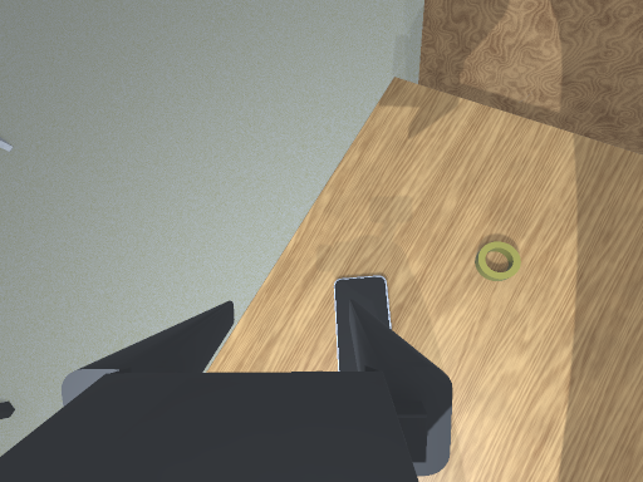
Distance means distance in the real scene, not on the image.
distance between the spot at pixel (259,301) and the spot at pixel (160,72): 2.272 m
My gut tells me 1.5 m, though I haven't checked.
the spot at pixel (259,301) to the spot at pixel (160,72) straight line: 2.272 m
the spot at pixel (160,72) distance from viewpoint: 2.103 m
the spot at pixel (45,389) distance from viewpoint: 1.628 m
